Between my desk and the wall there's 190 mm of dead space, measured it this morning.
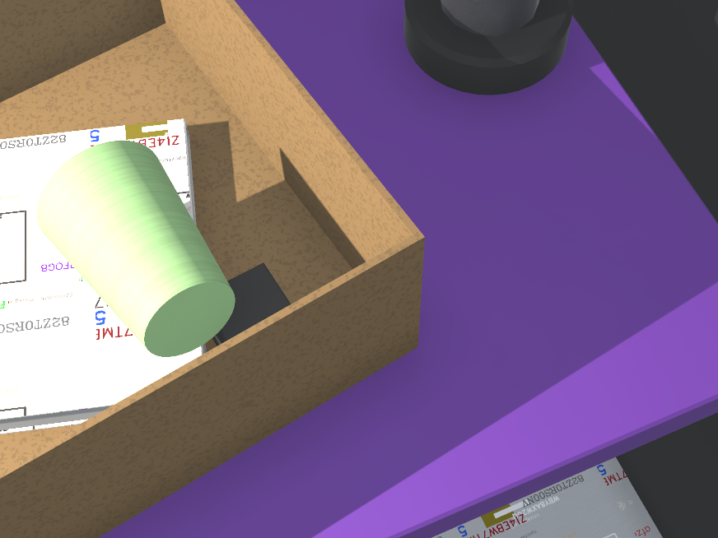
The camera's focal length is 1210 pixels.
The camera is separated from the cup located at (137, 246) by 619 mm.
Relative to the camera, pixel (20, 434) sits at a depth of 670 mm.
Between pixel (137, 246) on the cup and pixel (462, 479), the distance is 215 mm.
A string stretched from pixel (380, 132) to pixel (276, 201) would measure 85 mm.
